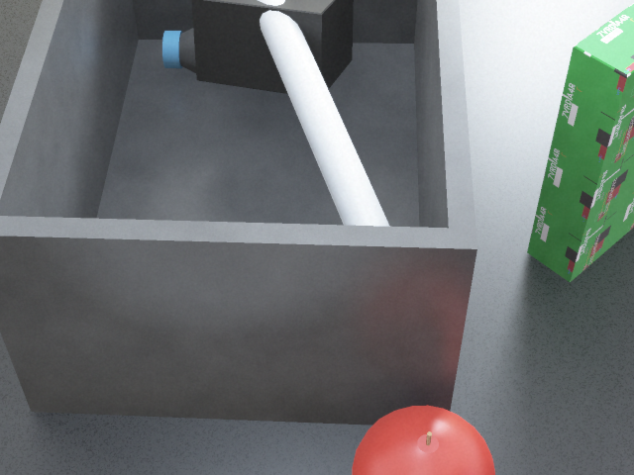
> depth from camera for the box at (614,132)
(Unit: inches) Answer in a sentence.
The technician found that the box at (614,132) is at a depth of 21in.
The distance between the lens and the box at (614,132) is 21in.
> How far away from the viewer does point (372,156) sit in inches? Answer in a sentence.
The distance from the camera to point (372,156) is 27in.
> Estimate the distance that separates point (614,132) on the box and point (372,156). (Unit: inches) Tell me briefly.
Straight-line distance, point (614,132) on the box to point (372,156): 7.4in.
